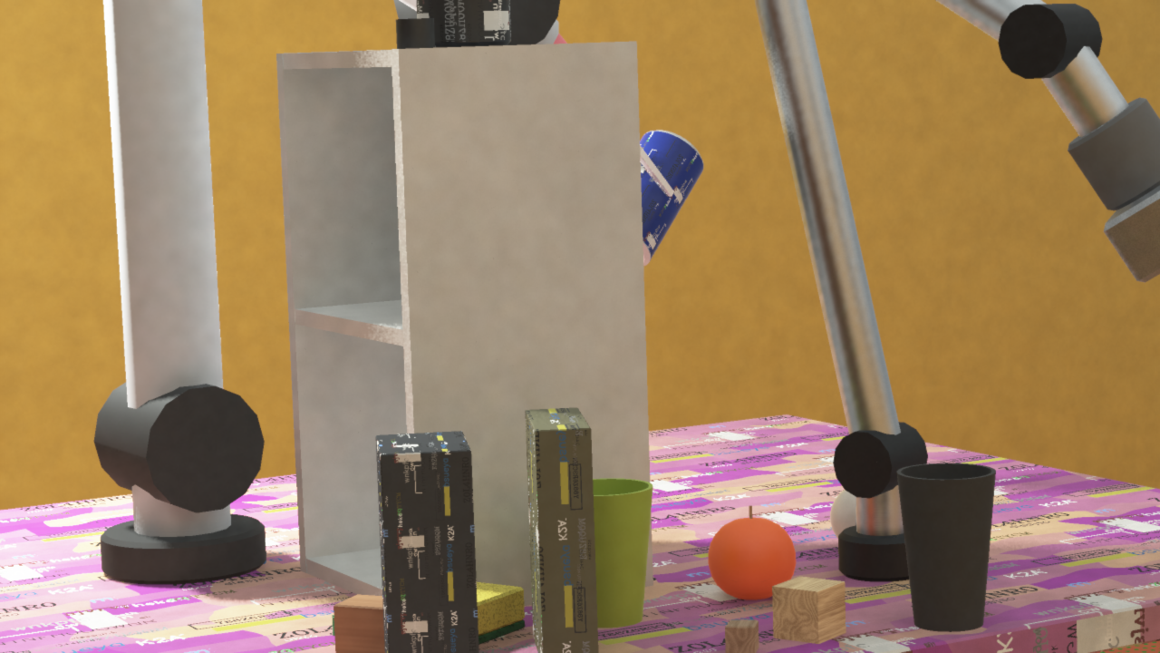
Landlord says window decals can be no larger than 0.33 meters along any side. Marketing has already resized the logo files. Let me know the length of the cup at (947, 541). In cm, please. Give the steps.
Depth ≈ 181.0 cm
Opposite edges: (946, 462), (946, 631)
Size in pixels = 631 - 462 = 169 px
Focal length ≈ 2470 px
Actual size = depth · size in pixels / focal length = 181.0 · 169 / 2470 = 12.4 cm
